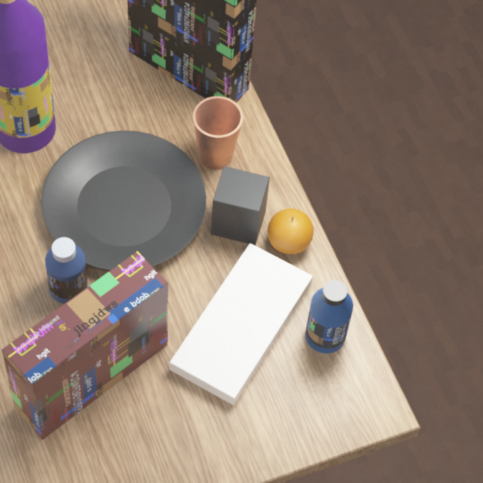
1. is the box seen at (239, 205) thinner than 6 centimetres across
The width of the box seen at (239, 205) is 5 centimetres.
Yep.
